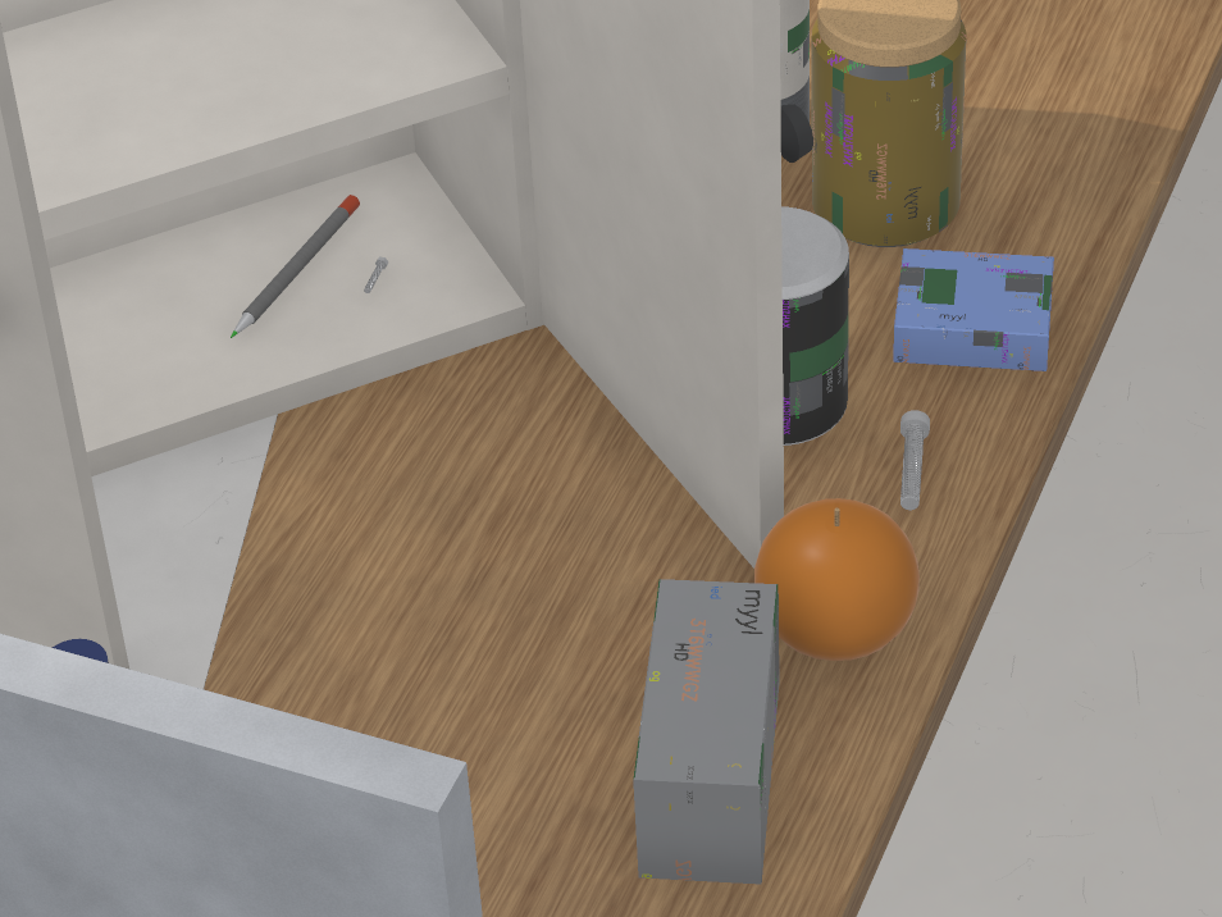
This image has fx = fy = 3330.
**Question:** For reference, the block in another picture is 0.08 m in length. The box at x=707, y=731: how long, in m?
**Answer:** I'd put the box at x=707, y=731 at 0.14 m.

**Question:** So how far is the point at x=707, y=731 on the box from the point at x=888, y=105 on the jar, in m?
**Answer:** 0.44 m

